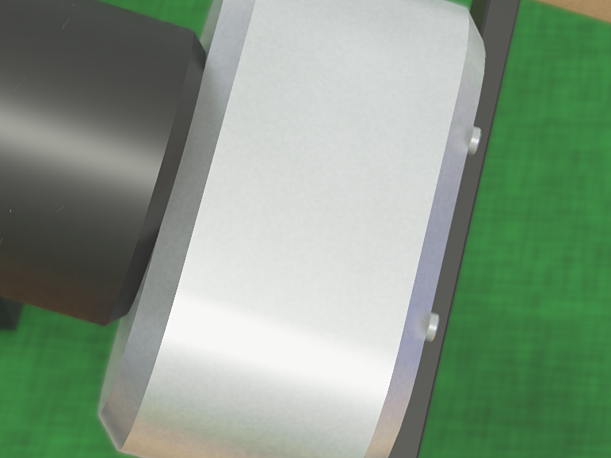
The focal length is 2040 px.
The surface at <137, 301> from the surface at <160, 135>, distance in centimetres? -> I'd say 2.7 cm.
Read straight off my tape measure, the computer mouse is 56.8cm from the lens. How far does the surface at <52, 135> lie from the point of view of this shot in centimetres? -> I'd estimate 32.2 cm.
